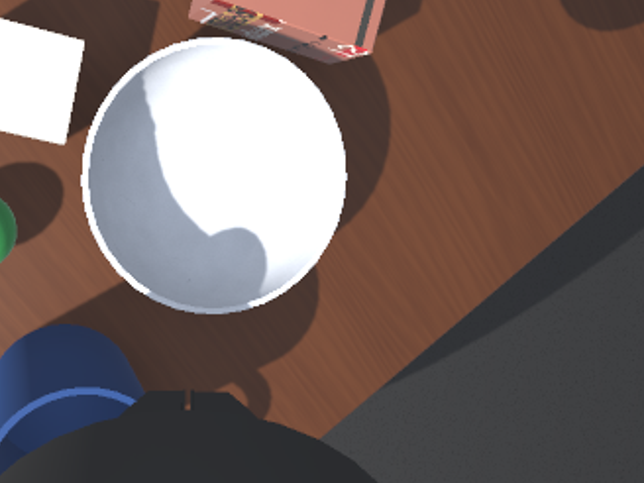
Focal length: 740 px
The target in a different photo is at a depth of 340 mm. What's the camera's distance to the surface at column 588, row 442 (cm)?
141.1 cm
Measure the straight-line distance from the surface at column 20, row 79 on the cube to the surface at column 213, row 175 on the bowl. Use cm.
11.9 cm
